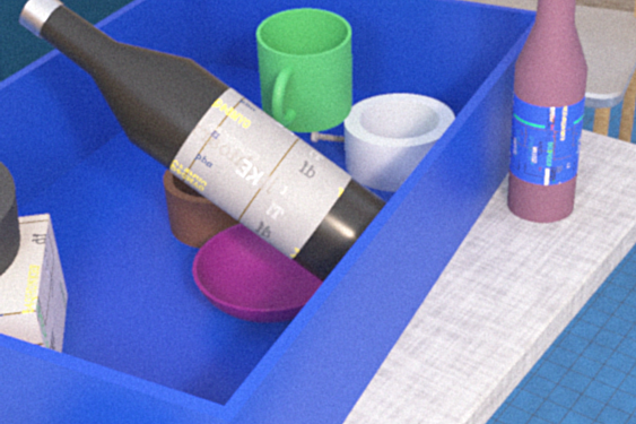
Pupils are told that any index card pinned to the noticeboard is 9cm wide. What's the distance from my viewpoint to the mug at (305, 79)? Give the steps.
Real size ~ 8.2 cm
Edges: (259, 71), (350, 69)
Apparent size = sqrt((350 - 259)**2 + (71 - 69)**2) = 91 px
Focal length ~ 1050 px
Depth = focal length * real size / apparent size = 1050 * 8.2 / 91 = 94.6 cm
